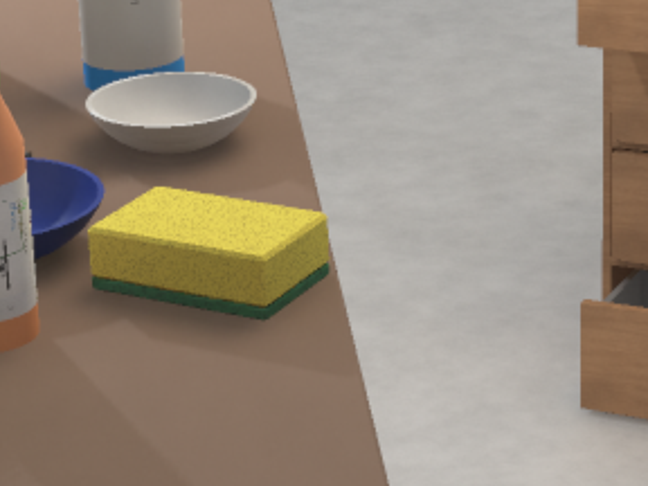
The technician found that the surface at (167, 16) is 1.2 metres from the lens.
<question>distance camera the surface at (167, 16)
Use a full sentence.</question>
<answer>Measured from the camera, the surface at (167, 16) is 1.2 metres away.</answer>
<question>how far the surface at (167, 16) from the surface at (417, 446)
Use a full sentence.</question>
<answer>The surface at (167, 16) and the surface at (417, 446) are 1.269 metres apart.</answer>
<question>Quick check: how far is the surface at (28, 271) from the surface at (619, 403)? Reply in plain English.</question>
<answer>Straight-line distance, the surface at (28, 271) to the surface at (619, 403): 1.559 metres.</answer>
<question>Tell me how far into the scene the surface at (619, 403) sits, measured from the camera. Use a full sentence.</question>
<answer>The surface at (619, 403) sits 2.446 metres from the camera.</answer>
